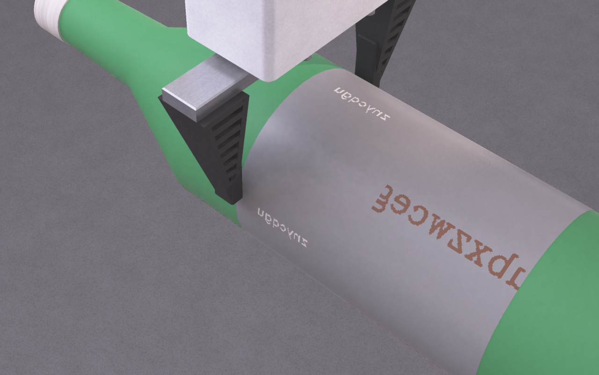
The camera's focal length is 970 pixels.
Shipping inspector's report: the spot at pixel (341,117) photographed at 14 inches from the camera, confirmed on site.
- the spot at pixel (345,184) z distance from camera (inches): 14
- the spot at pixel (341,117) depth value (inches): 14
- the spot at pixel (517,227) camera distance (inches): 13
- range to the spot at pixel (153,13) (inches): 94
